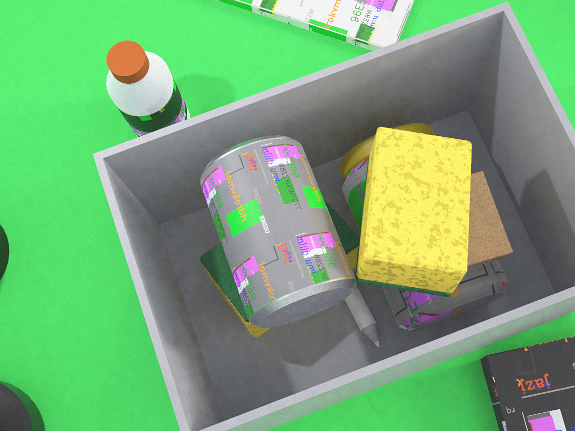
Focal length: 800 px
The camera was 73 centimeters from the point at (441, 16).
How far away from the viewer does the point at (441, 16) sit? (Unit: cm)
That's 73 centimetres.
